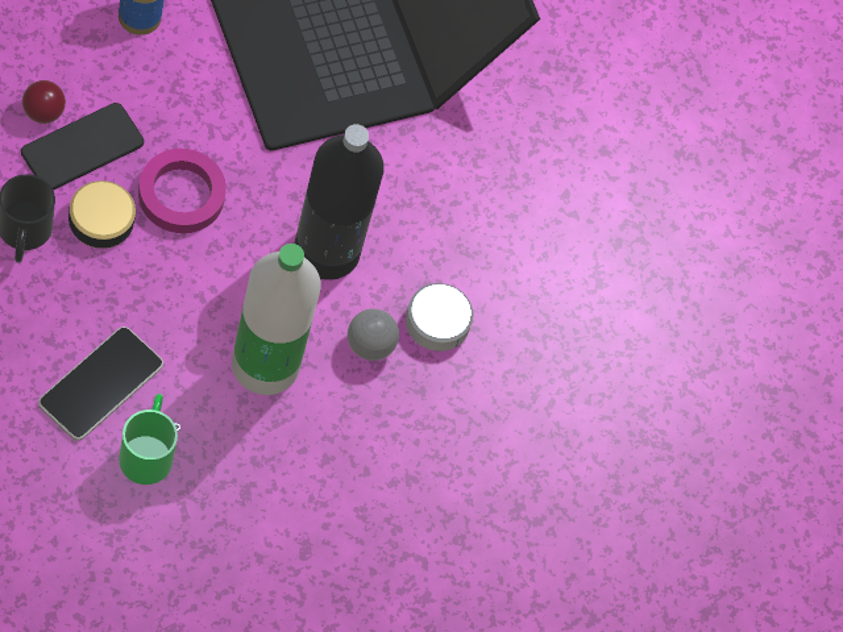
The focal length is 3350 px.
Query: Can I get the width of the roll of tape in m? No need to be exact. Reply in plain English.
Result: 0.1 metres wide.
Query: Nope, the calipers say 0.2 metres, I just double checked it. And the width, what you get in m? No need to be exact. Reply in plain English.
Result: It's 0.2 metres.
